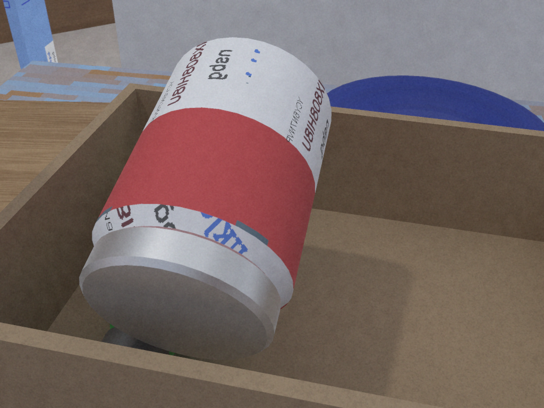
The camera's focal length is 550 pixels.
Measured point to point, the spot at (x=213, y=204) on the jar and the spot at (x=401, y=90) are 36 cm apart.
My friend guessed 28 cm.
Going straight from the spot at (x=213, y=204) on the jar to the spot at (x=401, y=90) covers 36 cm.
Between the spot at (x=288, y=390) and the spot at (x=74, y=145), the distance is 18 cm.
